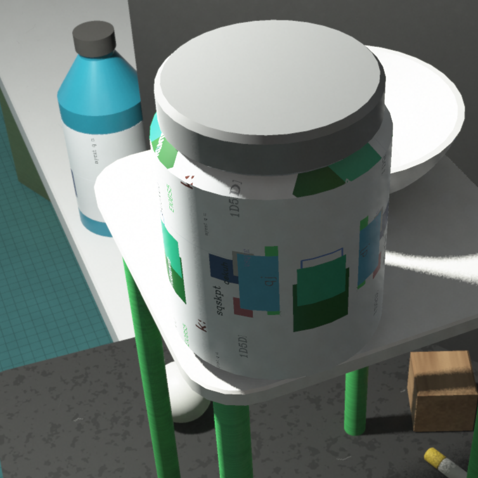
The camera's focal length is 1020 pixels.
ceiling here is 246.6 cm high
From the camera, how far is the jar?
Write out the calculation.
True size ≈ 7.6 cm
Edge pixels: (158, 200), (388, 200)
Size in the image = 388 - 158 = 230 px
Distance = focal length × true size / size in the image = 1020 × 7.6 / 230 = 33.7 cm
